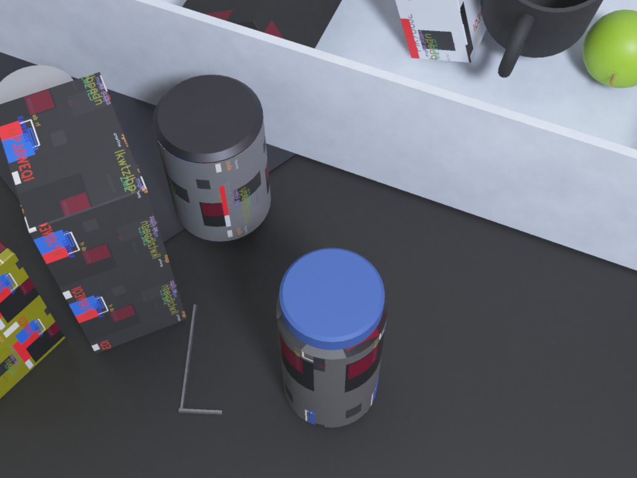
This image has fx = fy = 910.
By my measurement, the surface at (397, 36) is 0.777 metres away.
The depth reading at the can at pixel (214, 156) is 0.585 metres.
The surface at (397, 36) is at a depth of 0.777 metres.
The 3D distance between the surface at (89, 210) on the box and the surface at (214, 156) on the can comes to 0.114 metres.
